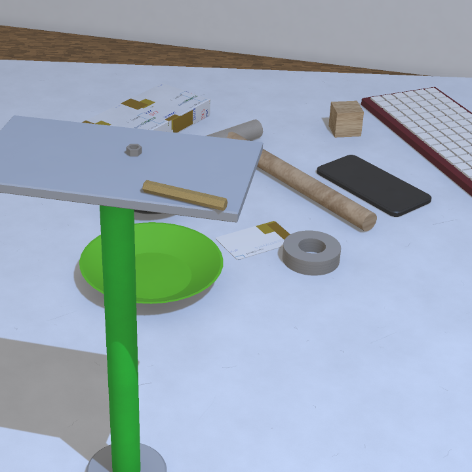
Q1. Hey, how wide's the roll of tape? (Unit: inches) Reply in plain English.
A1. Something like 2.6 in.

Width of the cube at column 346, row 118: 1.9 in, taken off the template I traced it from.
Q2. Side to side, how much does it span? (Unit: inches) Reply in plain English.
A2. It's 1.9 in.

